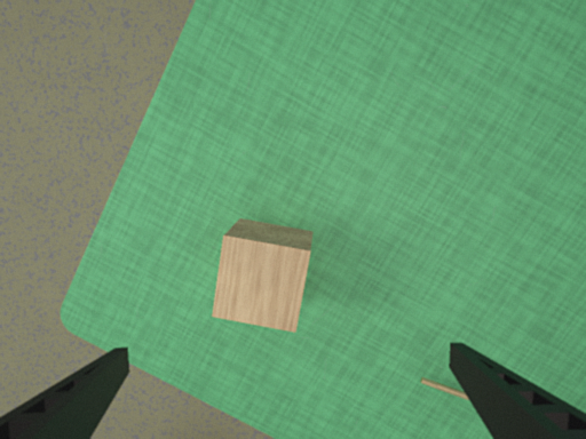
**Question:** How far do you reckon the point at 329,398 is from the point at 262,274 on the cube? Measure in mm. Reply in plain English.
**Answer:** Roughly 122 millimetres in a straight line.

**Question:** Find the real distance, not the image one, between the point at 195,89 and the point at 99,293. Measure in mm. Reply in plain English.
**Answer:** 153 millimetres or so.

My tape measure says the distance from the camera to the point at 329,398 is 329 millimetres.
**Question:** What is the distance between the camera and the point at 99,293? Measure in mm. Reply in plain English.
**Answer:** That's 326 millimetres.

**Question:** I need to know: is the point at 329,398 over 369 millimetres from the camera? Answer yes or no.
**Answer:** No.

